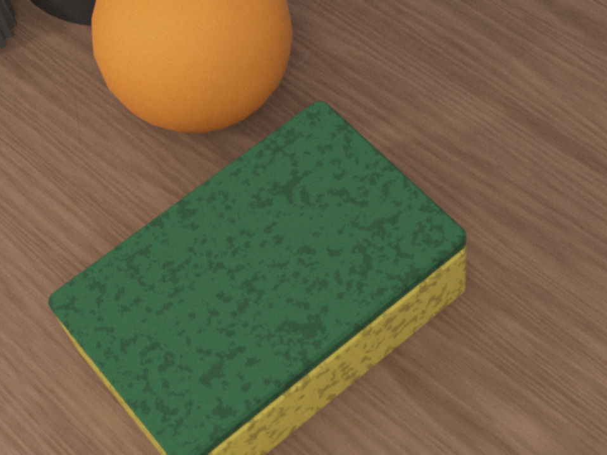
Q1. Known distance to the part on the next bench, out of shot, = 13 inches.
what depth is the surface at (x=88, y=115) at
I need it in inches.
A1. 17

